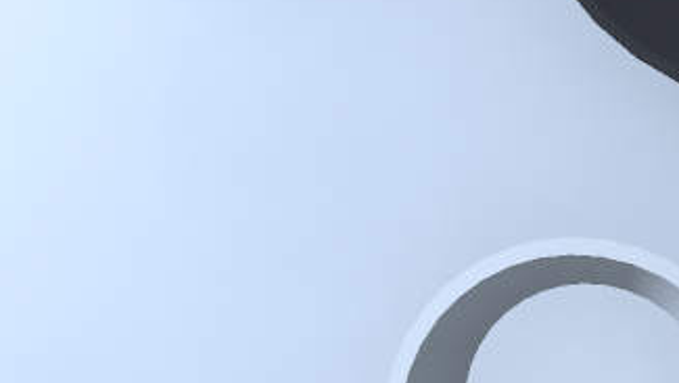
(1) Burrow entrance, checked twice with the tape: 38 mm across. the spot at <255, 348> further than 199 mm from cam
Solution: Yes.
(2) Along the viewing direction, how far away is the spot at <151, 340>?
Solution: 272 mm.
